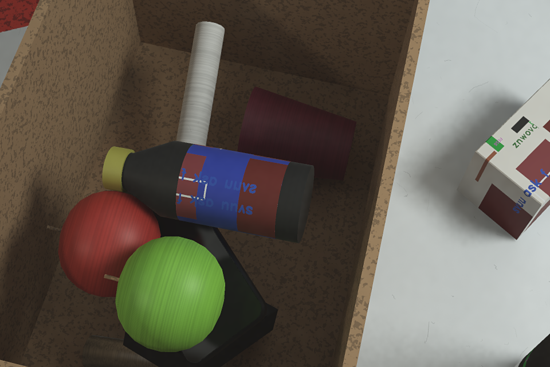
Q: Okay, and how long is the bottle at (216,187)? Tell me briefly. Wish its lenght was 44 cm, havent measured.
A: About 14.1 cm, I think.
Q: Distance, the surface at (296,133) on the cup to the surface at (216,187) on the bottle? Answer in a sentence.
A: That's roughly 17.6 cm.
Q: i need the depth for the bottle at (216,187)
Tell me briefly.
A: 56.5 cm, roughly.
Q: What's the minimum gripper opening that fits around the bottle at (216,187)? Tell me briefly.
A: 5.1 cm, roughly.
